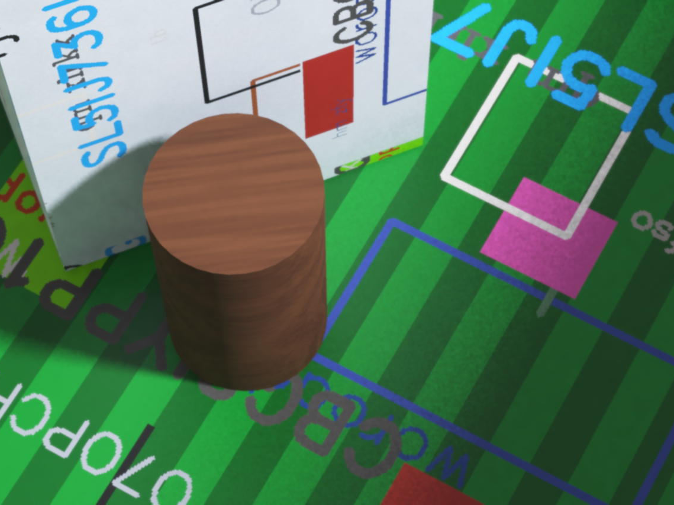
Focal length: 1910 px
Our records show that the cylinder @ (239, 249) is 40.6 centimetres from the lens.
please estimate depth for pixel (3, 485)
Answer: about 45.3 centimetres
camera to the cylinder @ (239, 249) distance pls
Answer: 40.6 centimetres
